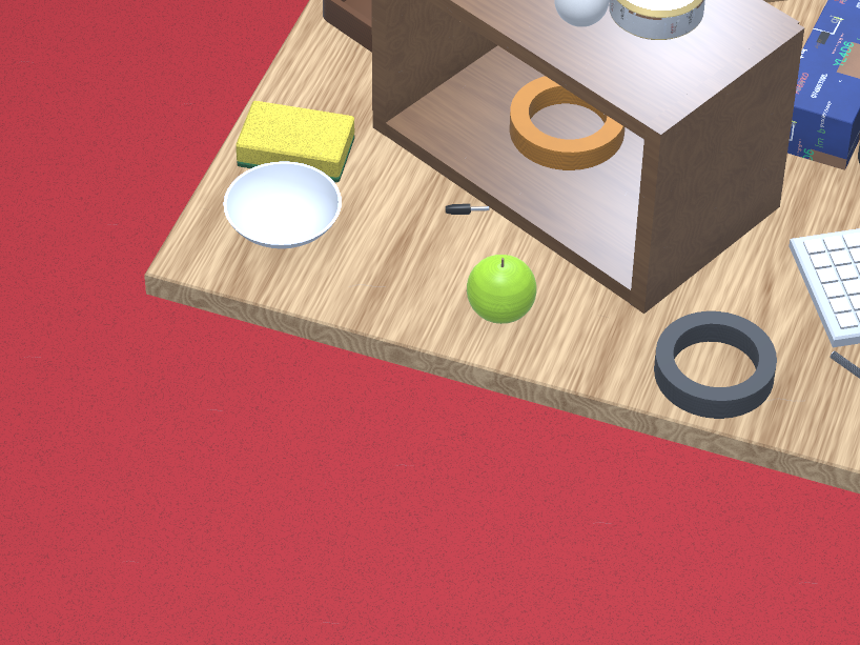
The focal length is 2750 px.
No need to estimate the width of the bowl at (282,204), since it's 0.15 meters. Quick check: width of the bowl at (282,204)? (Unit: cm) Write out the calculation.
Physical size ≈ 15.0 cm (as stated)
There's nothing to calculate: the width is 15.0 cm.
